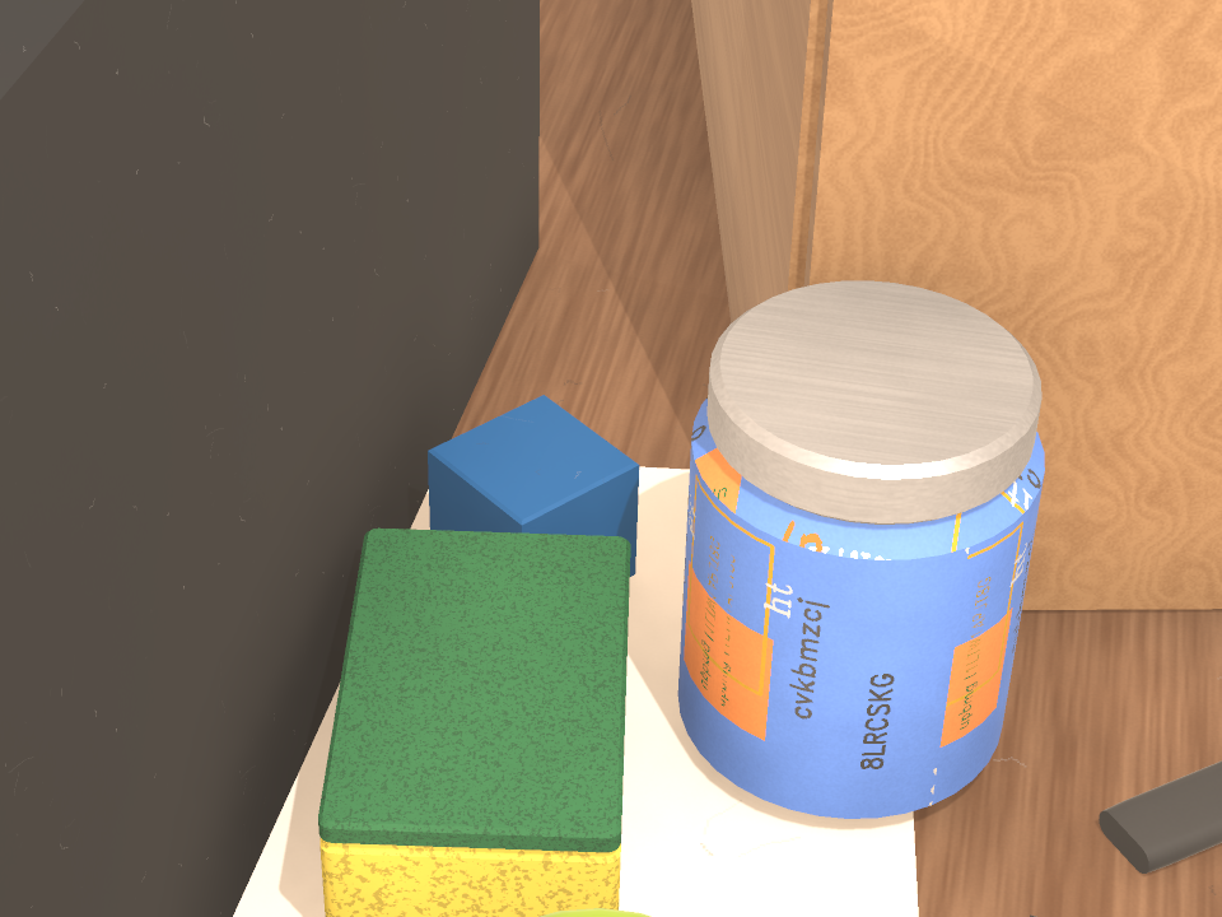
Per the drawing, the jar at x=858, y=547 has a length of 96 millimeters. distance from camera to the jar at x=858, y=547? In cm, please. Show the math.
True size = 9.6 cm (as stated)
Opposite edges: (808, 812), (896, 283)
Size in the image = sqrt((896 - 808)^2 + (812 - 283)^2) = 536 px
Focal length ≈ 2470 px
Depth = focal length * true size / size in the image = 2470 * 9.6 / 536 = 44.2 cm
